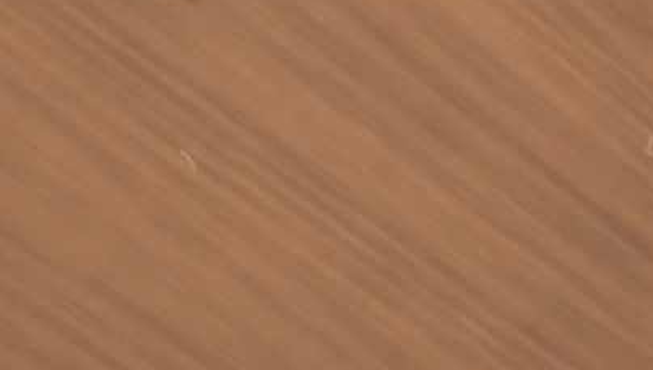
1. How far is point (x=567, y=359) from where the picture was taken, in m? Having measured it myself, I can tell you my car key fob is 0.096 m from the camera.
The depth is 0.269 m.
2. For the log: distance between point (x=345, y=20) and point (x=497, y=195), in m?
Somewhere around 0.068 m.
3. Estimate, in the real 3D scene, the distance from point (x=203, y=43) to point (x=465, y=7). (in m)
I'd say 0.074 m.
